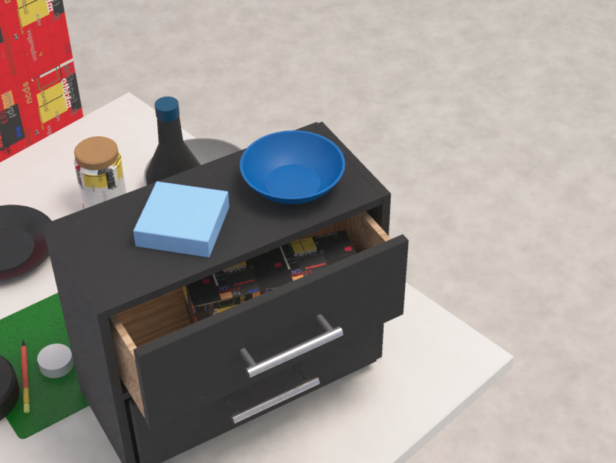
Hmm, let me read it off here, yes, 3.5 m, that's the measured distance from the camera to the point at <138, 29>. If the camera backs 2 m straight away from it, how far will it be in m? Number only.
5.5
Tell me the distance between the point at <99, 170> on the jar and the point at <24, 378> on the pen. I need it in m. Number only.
0.32
